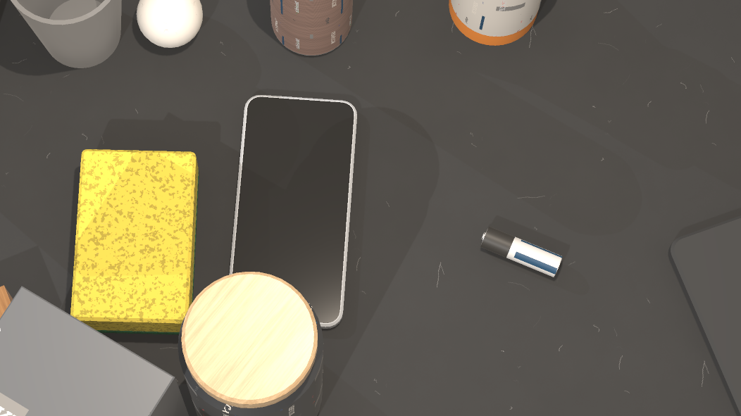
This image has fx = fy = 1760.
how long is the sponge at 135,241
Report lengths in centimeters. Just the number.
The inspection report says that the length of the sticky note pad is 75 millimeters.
11.4
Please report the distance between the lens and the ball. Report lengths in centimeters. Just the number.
112
